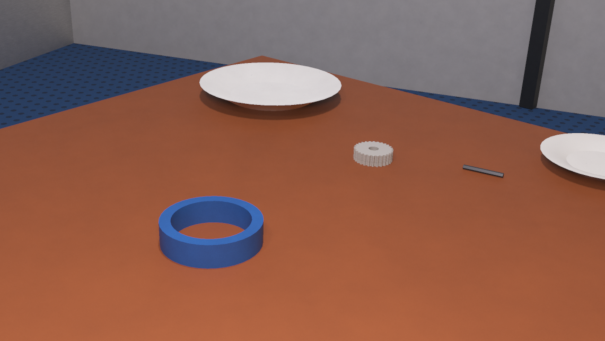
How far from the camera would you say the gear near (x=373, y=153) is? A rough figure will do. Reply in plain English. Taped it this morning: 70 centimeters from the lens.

70 centimeters.

